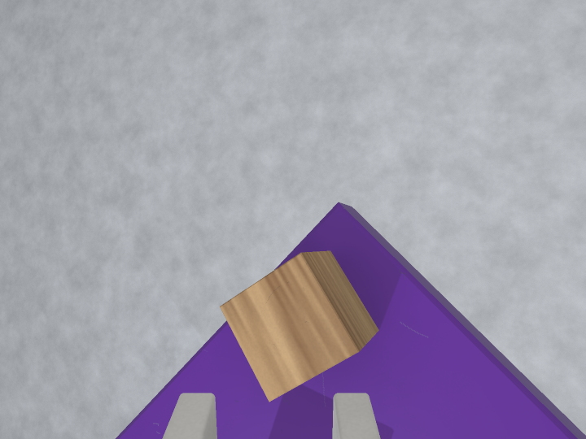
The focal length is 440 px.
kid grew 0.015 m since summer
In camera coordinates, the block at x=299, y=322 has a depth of 0.15 m.
